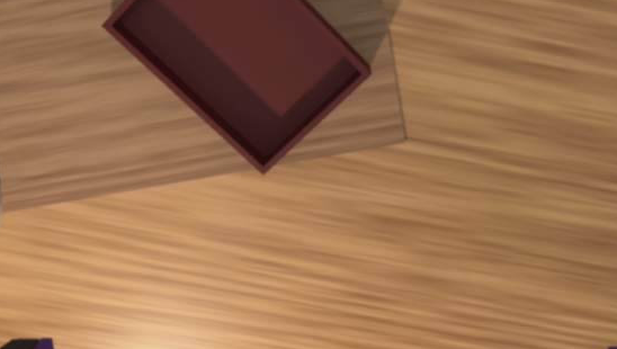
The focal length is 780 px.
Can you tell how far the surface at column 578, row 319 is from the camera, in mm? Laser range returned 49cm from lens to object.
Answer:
490 millimeters
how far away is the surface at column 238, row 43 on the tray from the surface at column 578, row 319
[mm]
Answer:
approx. 271 millimeters
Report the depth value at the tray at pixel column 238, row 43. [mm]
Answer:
approx. 426 millimeters
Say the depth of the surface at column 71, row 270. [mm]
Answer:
approx. 487 millimeters
